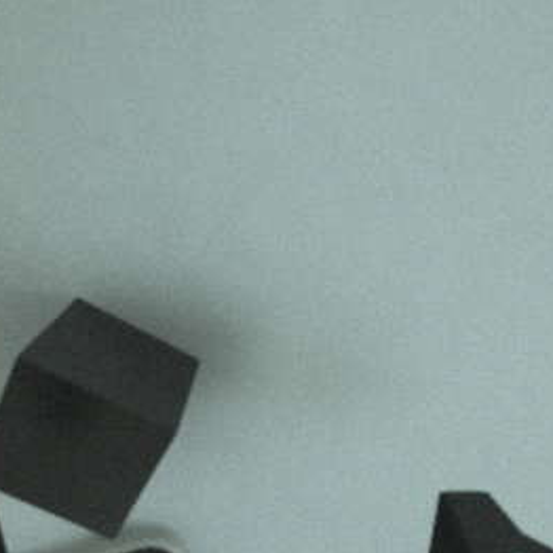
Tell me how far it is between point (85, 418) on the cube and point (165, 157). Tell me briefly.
Straight line: 6.3 centimetres.
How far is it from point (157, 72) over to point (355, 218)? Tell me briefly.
They're about 5.5 centimetres apart.
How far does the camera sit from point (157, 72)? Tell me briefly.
Point (157, 72) sits about 12.9 centimetres away.
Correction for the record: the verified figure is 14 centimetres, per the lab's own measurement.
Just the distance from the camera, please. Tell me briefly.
That's given as 14 centimetres.
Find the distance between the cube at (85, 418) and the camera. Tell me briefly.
12.3 centimetres from the camera.
